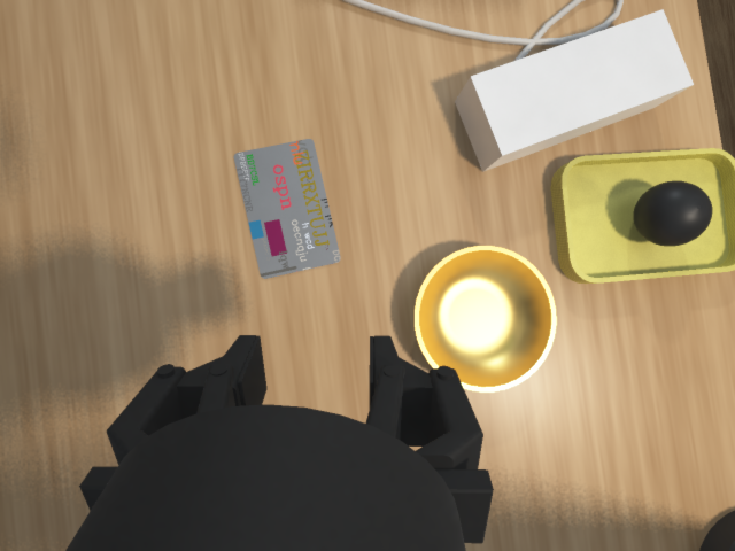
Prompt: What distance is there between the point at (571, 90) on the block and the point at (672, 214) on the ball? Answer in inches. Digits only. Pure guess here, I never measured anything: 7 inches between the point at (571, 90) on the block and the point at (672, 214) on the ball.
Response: 3.9

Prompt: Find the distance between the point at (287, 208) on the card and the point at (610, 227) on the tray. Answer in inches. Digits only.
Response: 8.9

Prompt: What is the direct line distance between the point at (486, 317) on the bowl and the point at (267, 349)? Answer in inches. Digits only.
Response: 5.8

